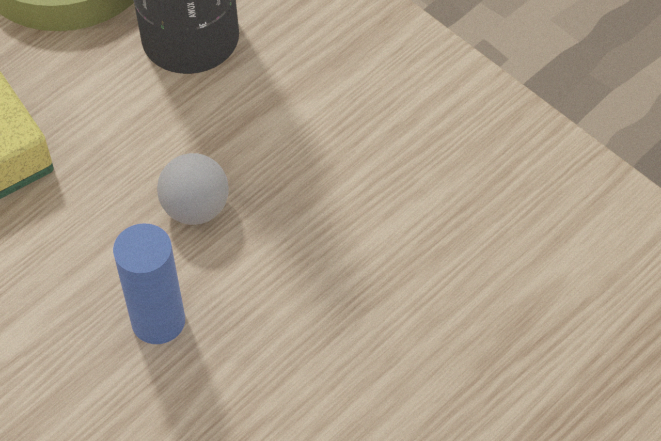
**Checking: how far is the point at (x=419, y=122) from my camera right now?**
0.946 m

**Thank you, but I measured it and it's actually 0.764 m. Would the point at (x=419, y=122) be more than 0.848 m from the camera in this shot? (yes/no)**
no

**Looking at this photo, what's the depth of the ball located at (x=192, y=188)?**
0.71 m

